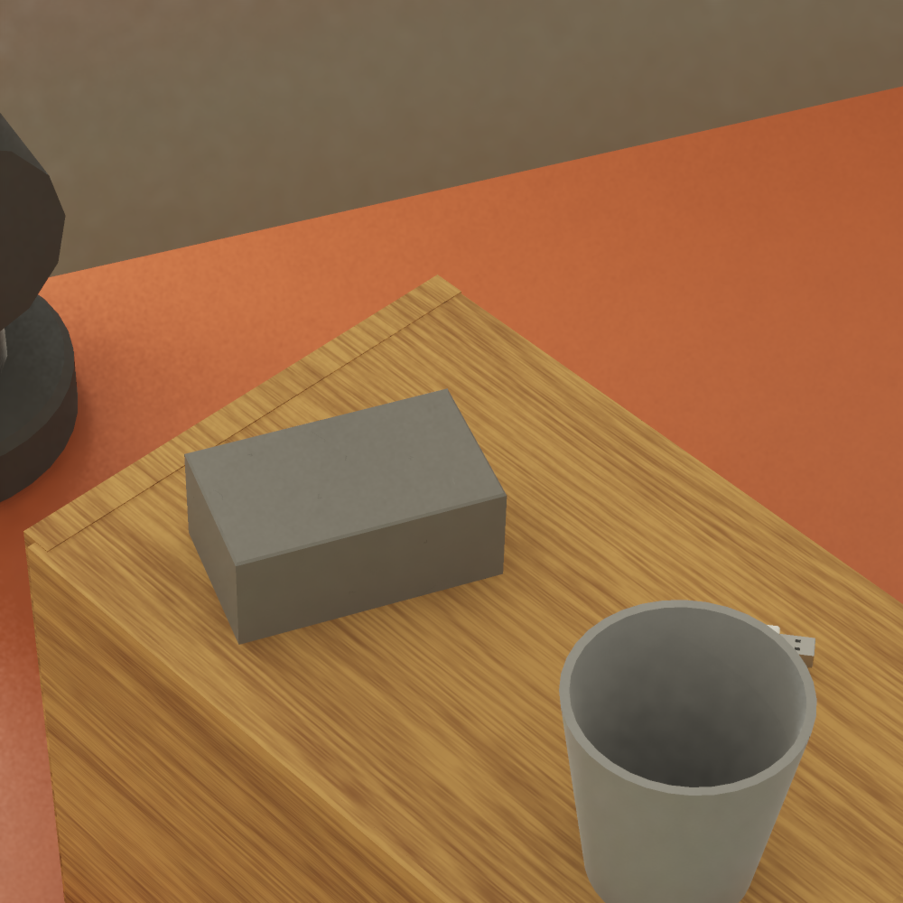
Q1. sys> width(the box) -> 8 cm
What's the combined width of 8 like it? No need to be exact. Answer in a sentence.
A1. That comes to 64 cm.

